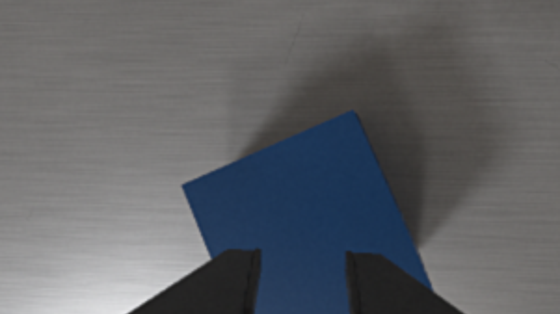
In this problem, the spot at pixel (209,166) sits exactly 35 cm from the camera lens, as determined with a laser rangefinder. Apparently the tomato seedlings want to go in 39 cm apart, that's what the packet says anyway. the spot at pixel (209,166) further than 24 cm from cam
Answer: yes
